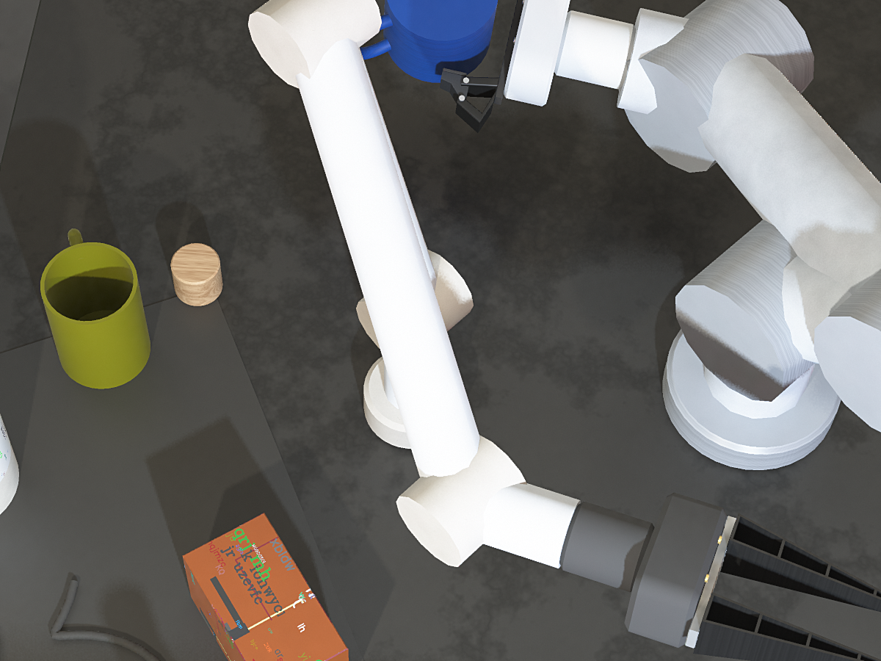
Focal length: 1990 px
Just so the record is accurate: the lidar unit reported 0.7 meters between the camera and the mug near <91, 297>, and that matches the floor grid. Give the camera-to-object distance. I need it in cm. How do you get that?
Depth = 70.0 cm (given)
Answer: 70.0 cm
